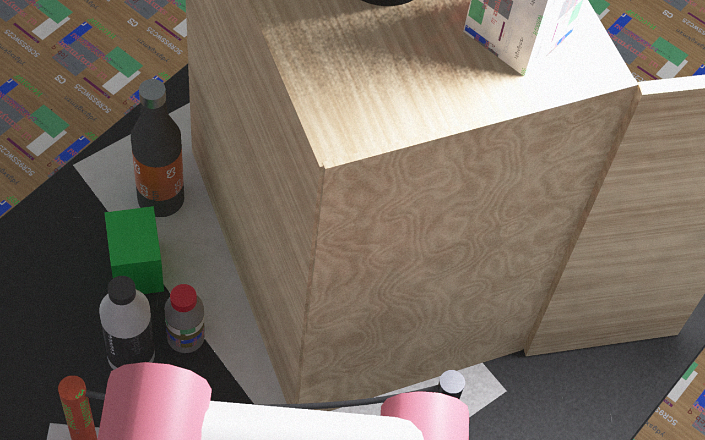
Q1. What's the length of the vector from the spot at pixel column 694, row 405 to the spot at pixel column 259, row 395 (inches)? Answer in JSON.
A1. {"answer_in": 52.7}

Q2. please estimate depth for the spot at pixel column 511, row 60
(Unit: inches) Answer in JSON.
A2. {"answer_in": 45.6}

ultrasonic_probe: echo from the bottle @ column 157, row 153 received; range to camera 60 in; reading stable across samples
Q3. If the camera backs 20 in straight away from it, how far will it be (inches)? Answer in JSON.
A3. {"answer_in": 80}

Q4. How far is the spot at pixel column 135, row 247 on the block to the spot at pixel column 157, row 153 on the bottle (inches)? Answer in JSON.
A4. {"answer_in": 4.4}

